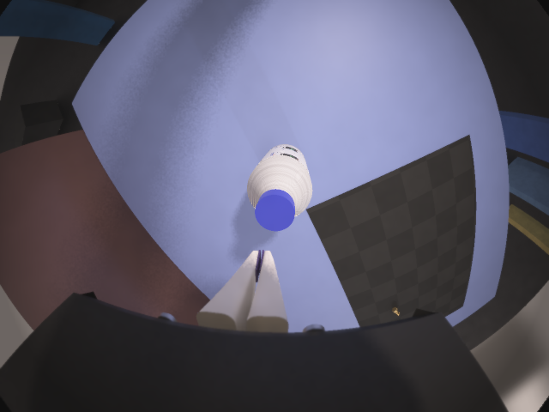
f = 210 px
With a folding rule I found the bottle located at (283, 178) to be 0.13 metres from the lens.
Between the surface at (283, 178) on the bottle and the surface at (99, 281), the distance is 0.351 metres.
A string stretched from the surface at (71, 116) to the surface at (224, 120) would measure 1.42 metres.
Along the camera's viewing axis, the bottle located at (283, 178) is 0.13 metres out.
